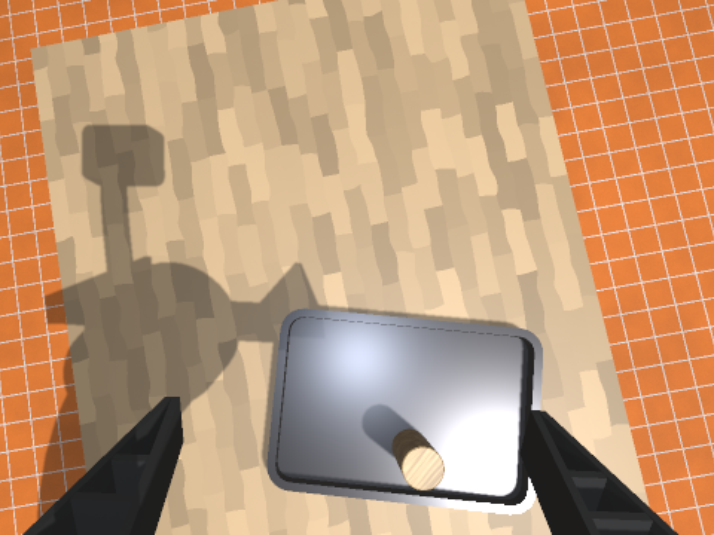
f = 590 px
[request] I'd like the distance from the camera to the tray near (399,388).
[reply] 14.2 in
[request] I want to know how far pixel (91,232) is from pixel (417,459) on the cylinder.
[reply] 9.7 in
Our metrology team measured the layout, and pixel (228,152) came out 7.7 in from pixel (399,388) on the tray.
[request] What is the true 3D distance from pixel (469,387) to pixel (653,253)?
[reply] 5.9 in
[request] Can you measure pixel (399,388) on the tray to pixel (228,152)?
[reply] 7.7 in
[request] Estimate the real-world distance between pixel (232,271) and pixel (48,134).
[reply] 6.4 in
